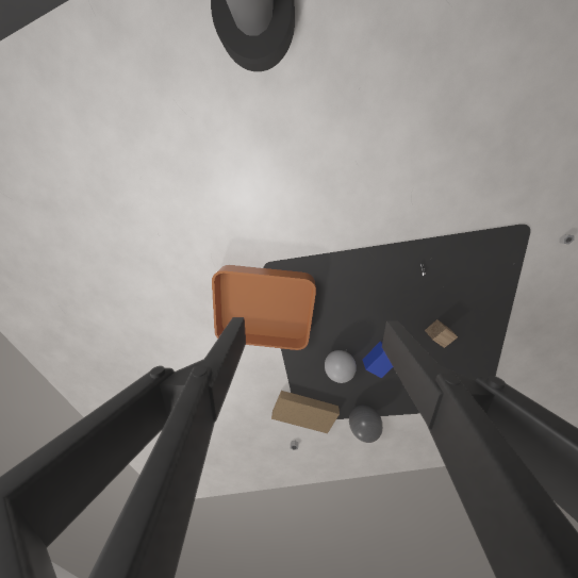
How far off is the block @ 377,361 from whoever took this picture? About 40.1 cm.
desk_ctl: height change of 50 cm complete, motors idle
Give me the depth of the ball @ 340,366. About 38.2 cm.
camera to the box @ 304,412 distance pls About 47.5 cm.
